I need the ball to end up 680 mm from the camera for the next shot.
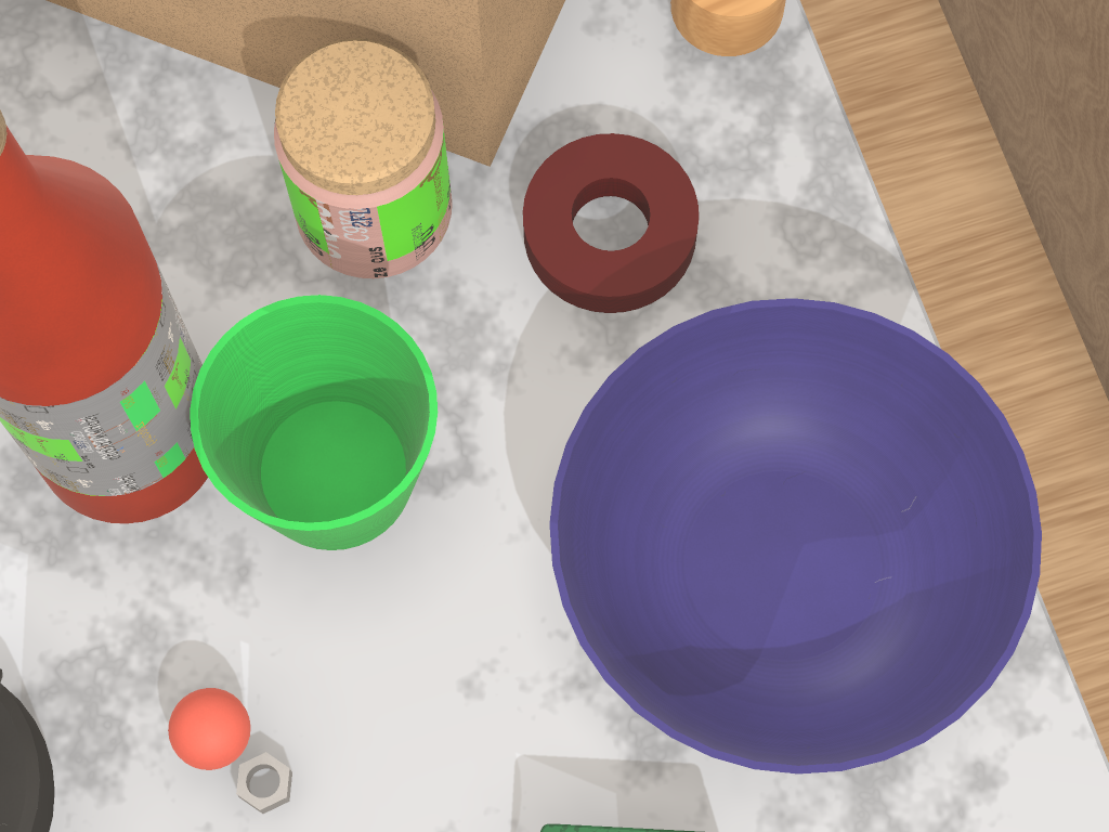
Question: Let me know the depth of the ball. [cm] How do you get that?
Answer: Actual size ≈ 3.0 cm
Edges: (180, 758), (238, 699)
Apparent size = √((238 - 180)² + (758 - 699)²) = 83 px
Focal length ≈ 2360 px
Distance = focal length × actual size / apparent size = 2360 × 3.0 / 83 = 85.3 cm
